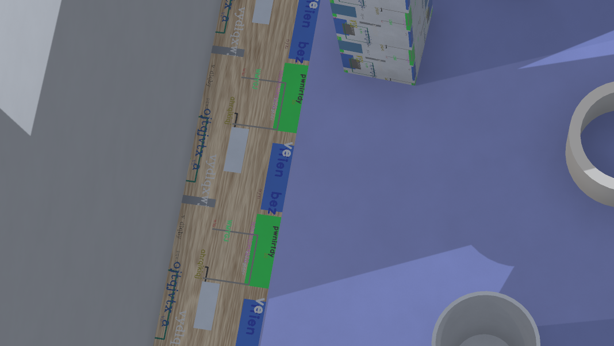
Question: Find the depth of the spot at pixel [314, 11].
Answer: Around 7.5 feet.

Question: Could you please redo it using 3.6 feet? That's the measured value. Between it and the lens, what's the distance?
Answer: 3.6 feet.

